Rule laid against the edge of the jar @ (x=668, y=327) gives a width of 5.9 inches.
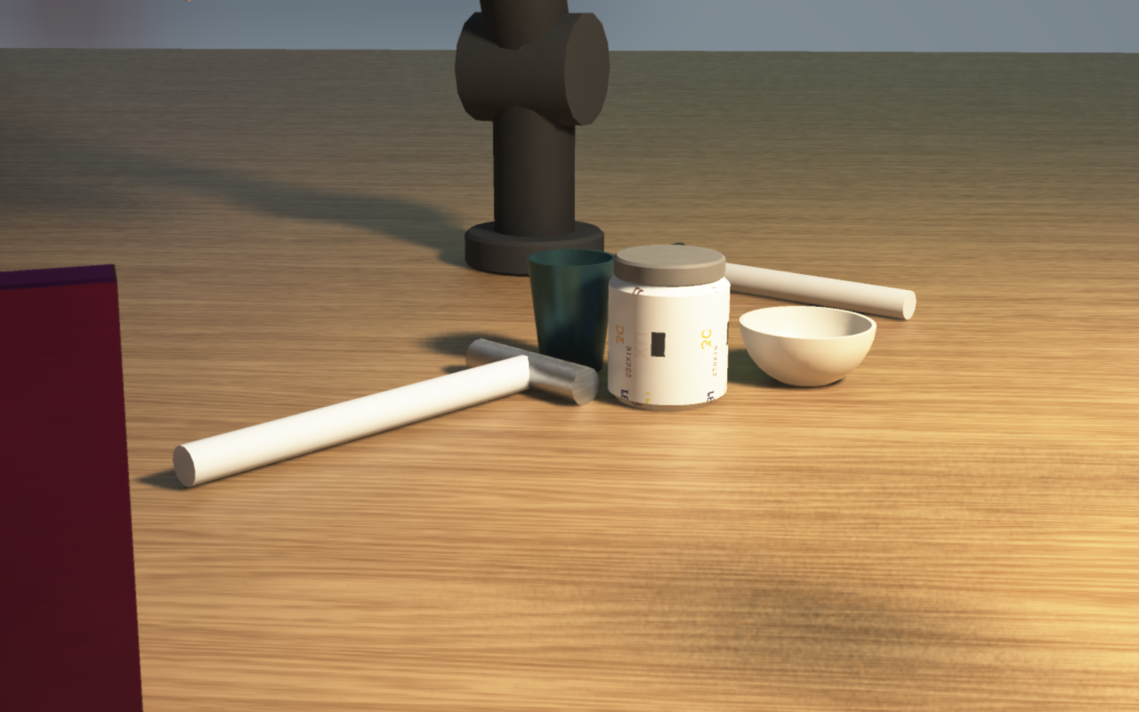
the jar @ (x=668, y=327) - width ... 5.9 inches
